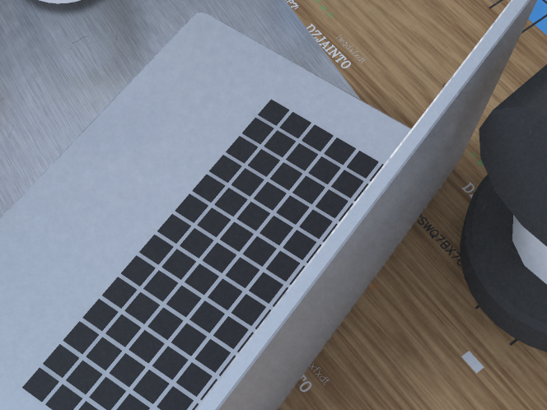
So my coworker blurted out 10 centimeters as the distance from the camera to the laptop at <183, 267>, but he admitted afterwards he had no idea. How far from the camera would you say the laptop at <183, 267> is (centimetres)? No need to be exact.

70 centimeters.

